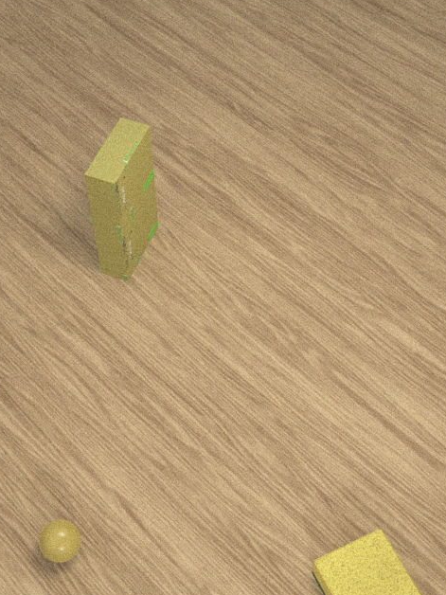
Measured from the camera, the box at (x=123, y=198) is 94.6cm away.
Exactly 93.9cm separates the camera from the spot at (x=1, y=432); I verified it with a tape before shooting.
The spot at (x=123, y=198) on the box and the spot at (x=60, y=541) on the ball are 35.4cm apart.
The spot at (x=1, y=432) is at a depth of 93.9cm.
